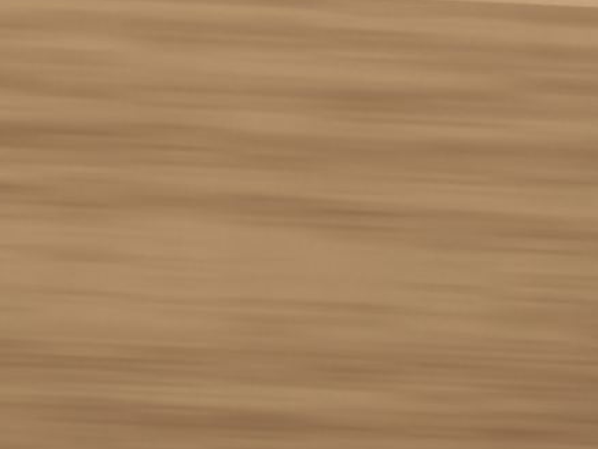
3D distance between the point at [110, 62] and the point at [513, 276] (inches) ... 4.2
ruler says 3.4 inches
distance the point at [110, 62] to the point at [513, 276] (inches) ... 3.4
